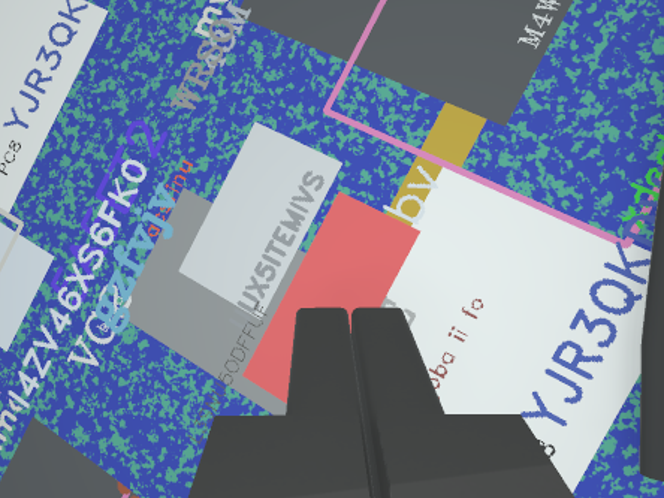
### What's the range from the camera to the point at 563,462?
~12.6 centimetres.

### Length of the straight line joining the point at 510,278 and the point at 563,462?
~5.8 centimetres.

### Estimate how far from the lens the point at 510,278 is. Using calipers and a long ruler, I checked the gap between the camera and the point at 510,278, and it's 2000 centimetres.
Roughly 13.4 centimetres. The 2000 centimetres figure must have the wrong number or unit.

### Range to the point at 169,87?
~16.3 centimetres.

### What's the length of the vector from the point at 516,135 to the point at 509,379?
~7.9 centimetres.

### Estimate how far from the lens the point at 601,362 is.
~12.7 centimetres.

